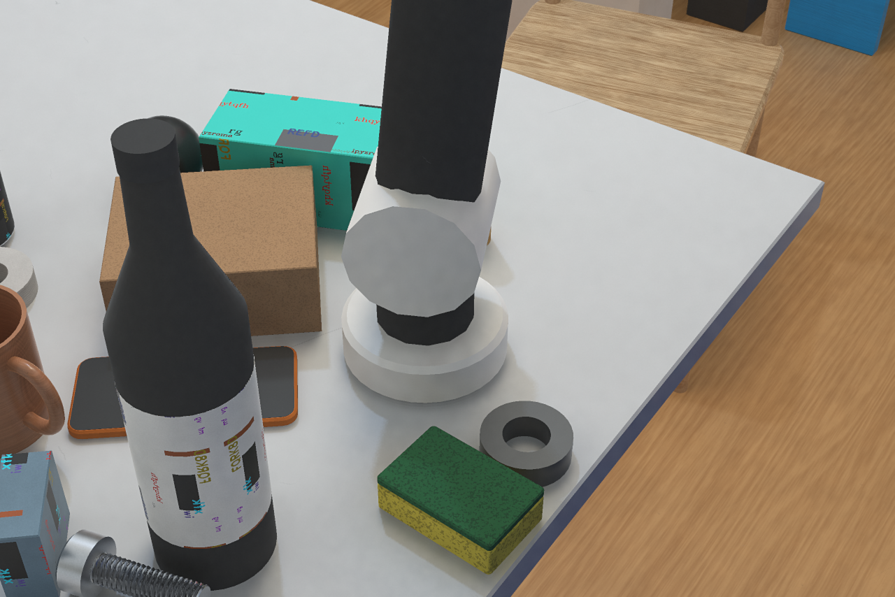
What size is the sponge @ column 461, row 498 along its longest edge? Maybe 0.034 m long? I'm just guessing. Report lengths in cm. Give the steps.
Depth ≈ 80.7 cm
Edge pixels: (397, 457), (524, 537)
Size in pixels = √((524 − 397)² + (537 − 457)²) = 150 px
Focal length ≈ 1290 px
Physical size = depth × size in pixels / focal length = 80.7 × 150 / 1290 = 9.4 cm
